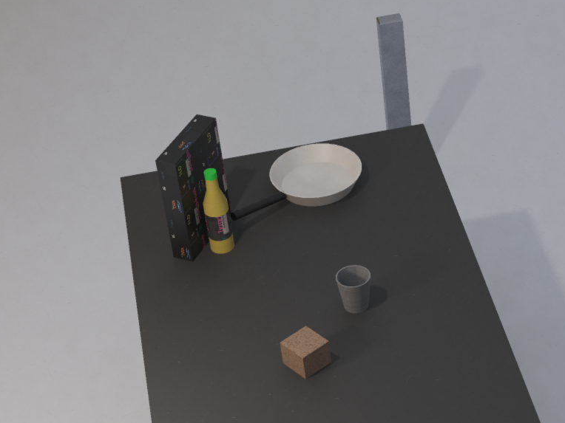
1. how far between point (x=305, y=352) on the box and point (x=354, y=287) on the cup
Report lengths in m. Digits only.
0.22
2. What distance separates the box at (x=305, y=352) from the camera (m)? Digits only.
3.94
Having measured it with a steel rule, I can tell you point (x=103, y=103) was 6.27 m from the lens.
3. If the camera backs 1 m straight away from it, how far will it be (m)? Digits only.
7.27
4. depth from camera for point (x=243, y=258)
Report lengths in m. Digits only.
4.35
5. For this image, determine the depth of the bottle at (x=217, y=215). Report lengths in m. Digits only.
4.3
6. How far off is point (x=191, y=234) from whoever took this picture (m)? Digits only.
4.32
